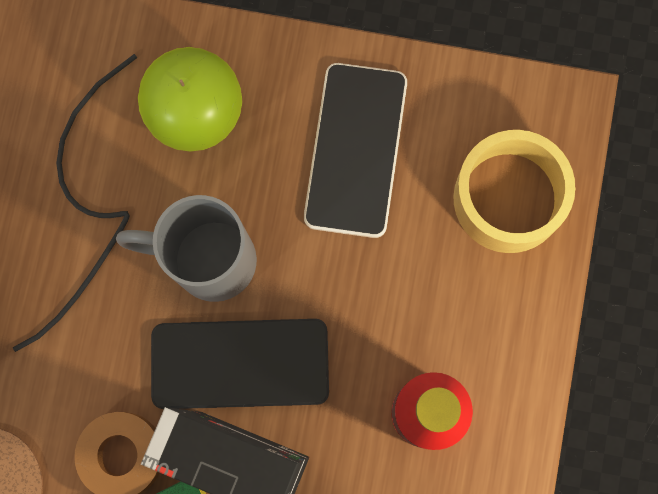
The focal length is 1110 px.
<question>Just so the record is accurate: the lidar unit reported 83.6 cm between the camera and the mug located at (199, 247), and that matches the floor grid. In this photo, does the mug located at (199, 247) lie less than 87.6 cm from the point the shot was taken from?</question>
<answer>yes</answer>
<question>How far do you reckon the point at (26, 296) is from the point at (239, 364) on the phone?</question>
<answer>17.1 cm</answer>
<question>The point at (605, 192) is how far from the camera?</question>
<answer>156.3 cm</answer>
